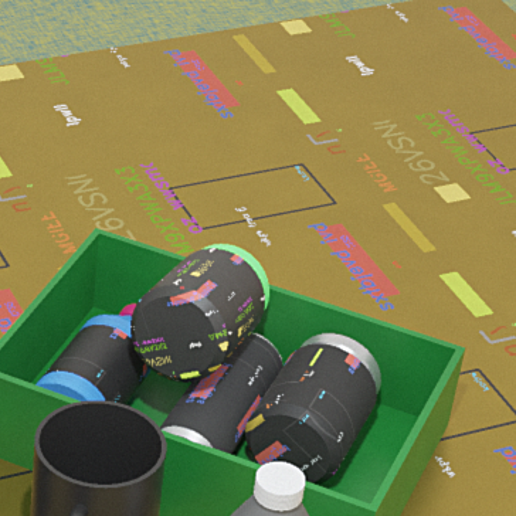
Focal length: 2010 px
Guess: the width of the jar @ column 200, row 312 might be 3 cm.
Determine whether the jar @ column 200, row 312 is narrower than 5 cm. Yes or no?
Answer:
No
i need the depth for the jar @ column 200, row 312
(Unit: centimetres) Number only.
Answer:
140
